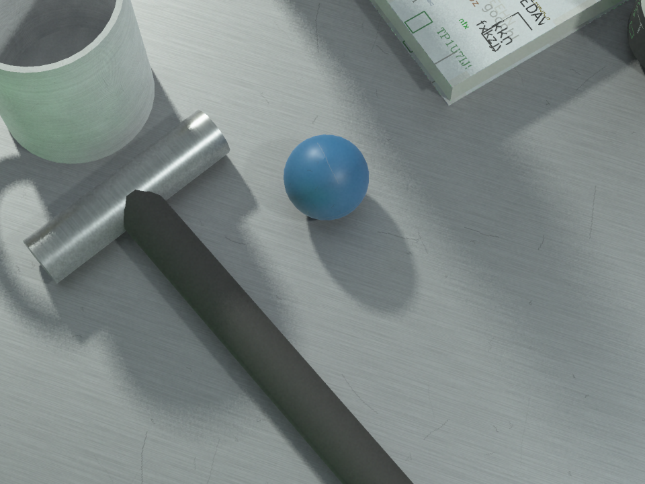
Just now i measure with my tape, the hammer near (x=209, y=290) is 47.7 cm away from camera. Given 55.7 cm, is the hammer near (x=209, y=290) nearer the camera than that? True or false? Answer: true
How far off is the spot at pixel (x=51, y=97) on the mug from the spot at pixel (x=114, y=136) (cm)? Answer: 5 cm
